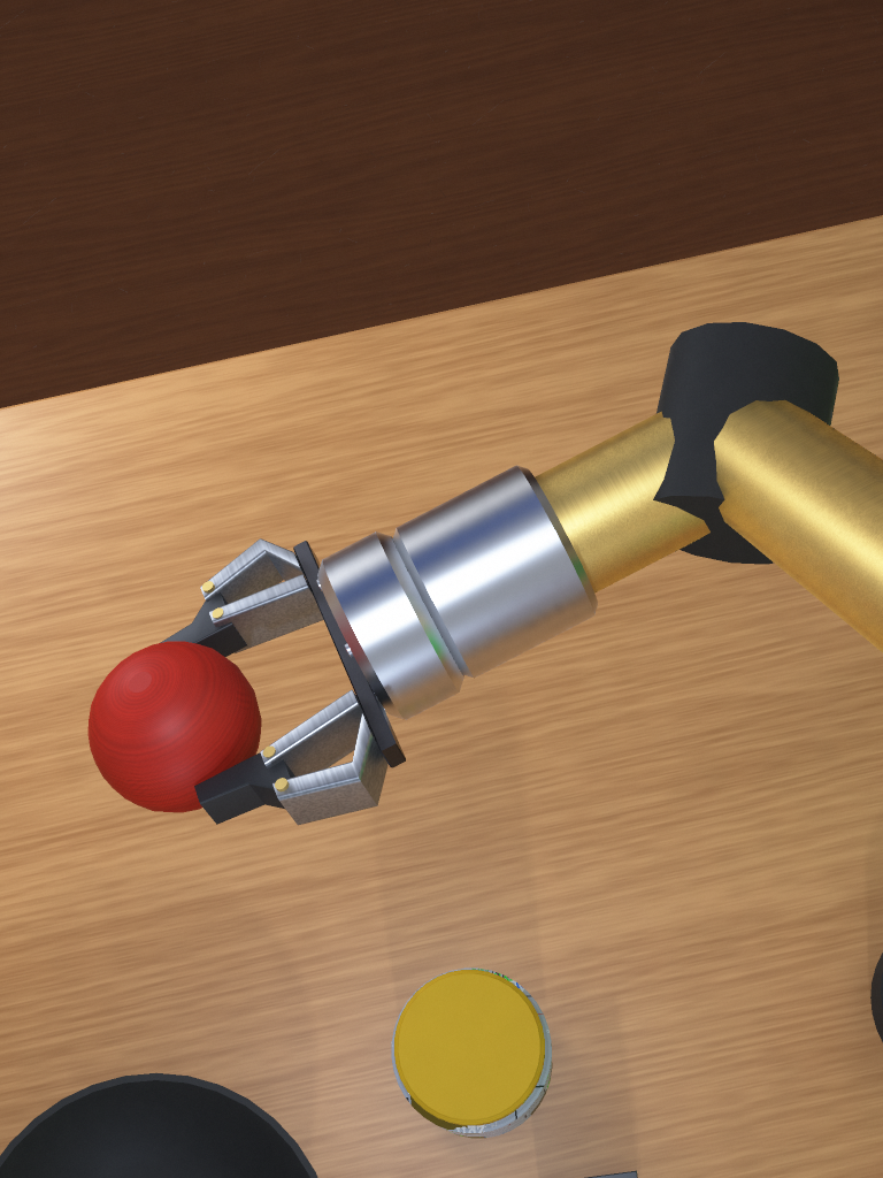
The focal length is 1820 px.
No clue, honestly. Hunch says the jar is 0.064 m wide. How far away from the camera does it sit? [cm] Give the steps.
Actual size ≈ 6.7 cm
Edges: (391, 1053), (551, 1053)
Size in pixels = 551 − 391 = 160 px
Distance = focal length × actual size / size in pixels = 1820 × 6.7 / 160 = 76.2 cm
